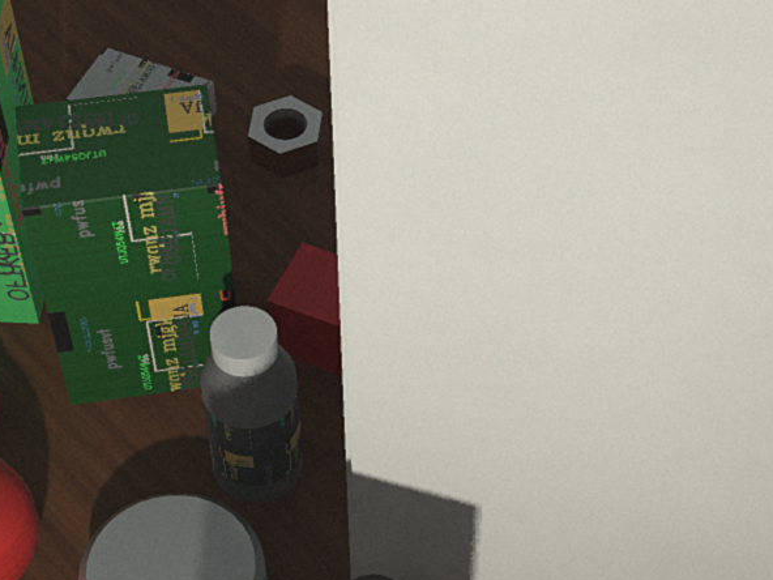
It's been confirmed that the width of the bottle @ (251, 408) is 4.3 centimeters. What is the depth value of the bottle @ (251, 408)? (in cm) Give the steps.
Real span = 4.3 cm, as given
Endpoints: (204, 409), (297, 399)
Span in the image = √((297 - 204)² + (409 - 399)²) = 94 px
Focal length ≈ 1820 px
Depth = focal length × real span / span in the image = 1820 × 4.3 / 94 = 83.3 cm
